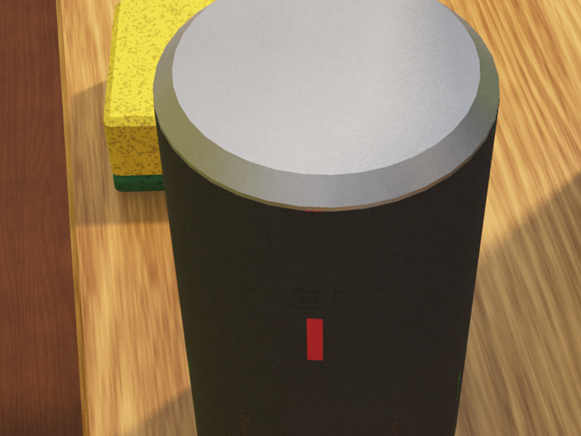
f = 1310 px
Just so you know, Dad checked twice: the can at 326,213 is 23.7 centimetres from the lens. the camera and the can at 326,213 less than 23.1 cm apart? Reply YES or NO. NO
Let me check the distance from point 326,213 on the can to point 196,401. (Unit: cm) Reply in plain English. Taking depth into account, point 326,213 on the can and point 196,401 are 9.8 cm apart.
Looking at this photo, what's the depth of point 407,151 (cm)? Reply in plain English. Point 407,151 has a depth from the camera of 23.9 cm.
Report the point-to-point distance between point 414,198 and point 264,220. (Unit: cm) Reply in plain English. The straight-line distance between point 414,198 and point 264,220 is 2.8 cm.
